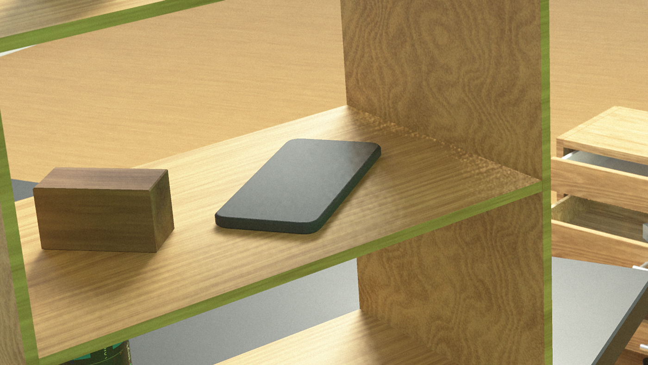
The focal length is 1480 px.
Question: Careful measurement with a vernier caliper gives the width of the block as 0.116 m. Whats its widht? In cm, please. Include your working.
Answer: True span = 11.6 cm (as stated)
There's nothing to calculate: the width is 11.6 cm.
